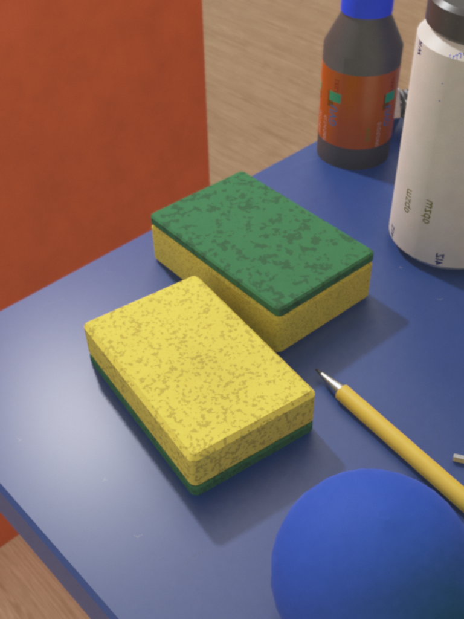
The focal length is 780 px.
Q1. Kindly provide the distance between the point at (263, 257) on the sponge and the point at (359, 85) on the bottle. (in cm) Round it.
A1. 14cm.

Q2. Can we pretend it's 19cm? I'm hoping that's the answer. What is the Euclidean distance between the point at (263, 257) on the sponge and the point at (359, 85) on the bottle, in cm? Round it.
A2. 14cm.

